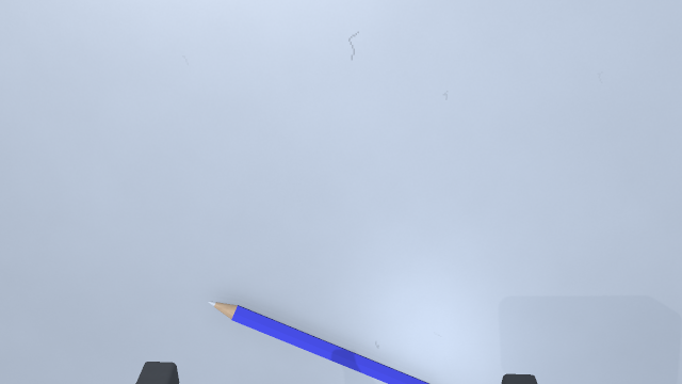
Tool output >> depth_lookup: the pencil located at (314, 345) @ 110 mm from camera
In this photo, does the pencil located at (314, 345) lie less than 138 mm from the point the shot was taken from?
yes
